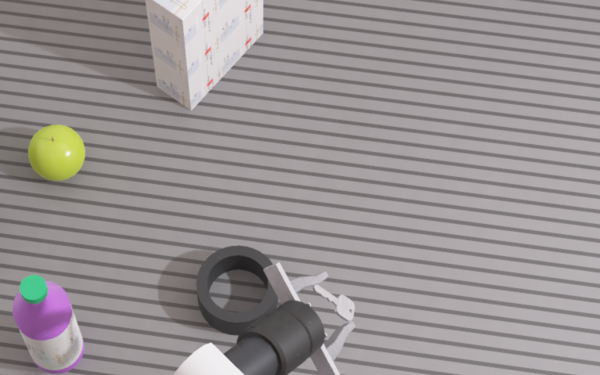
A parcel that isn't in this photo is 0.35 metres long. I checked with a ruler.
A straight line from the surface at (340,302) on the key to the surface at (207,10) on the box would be 0.47 metres long.
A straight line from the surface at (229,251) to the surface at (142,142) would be 0.22 metres long.
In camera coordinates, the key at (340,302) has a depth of 1.46 metres.
